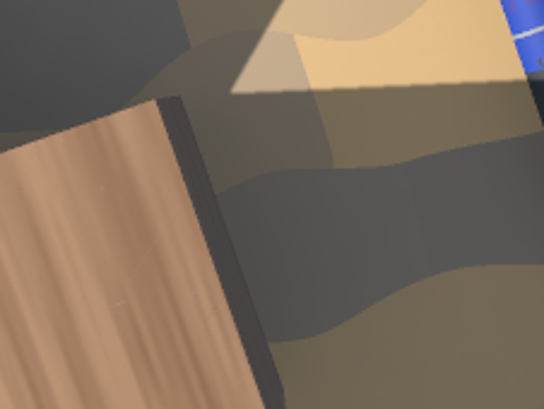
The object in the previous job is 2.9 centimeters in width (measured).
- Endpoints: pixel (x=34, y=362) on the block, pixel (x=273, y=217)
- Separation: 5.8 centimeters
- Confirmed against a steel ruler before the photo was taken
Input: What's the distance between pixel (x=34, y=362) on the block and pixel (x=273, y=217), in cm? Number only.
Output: 5.8
